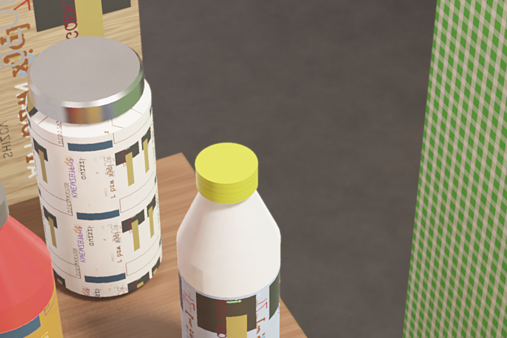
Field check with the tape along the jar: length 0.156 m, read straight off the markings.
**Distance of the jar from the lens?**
0.748 m.

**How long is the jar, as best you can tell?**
0.156 m.

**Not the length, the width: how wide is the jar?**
0.067 m.

